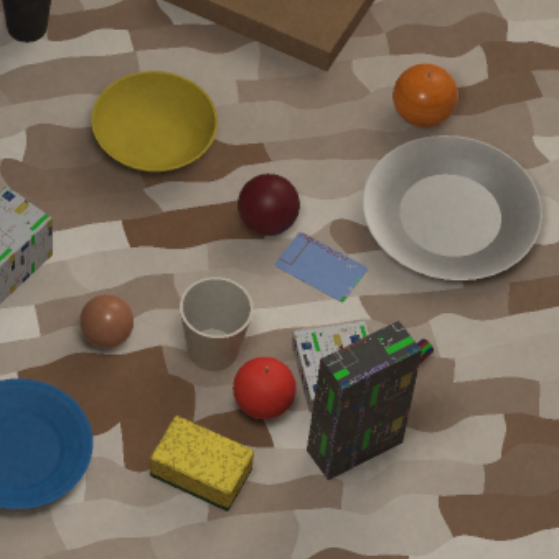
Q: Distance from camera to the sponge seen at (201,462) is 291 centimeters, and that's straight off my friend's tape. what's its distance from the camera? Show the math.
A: Depth ~ 291.0 cm (as stated)
Answer: 291.0 cm
